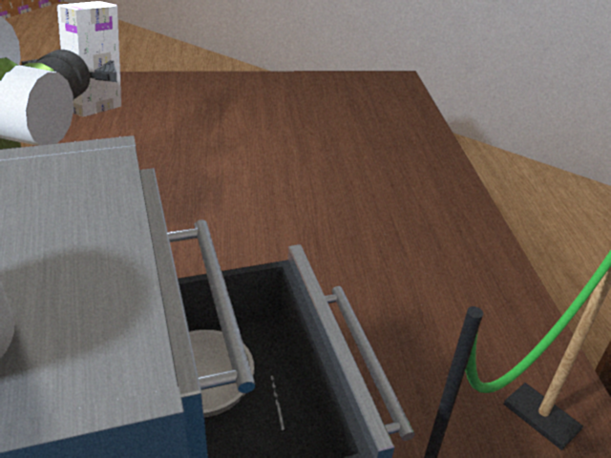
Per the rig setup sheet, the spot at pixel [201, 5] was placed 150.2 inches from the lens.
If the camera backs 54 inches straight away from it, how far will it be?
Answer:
That would be 204.2 inches.
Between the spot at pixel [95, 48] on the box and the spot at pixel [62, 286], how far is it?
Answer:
It comes to 30.5 inches.
